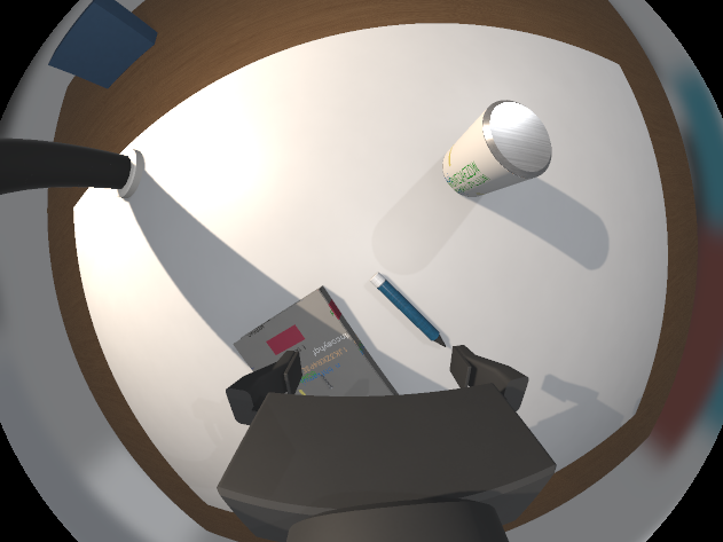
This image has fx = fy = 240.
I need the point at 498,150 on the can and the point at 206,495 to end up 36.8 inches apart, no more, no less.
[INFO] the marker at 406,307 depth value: 10.5 inches
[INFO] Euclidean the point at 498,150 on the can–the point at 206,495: 38.9 inches
